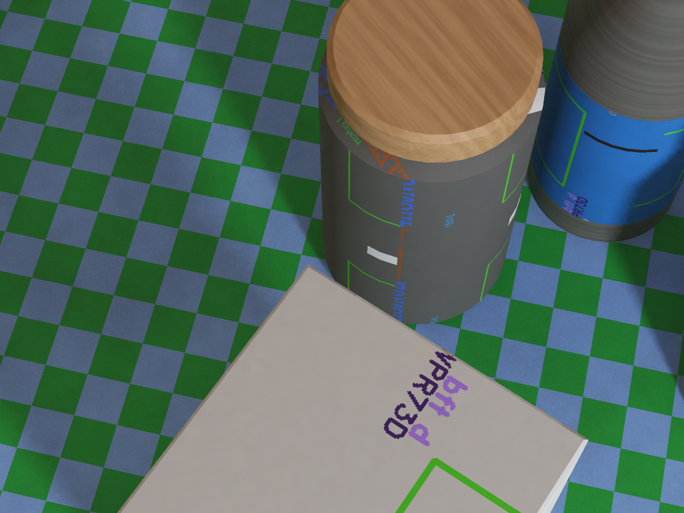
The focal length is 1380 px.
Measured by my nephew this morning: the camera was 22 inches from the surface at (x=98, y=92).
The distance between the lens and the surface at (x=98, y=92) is 22 inches.
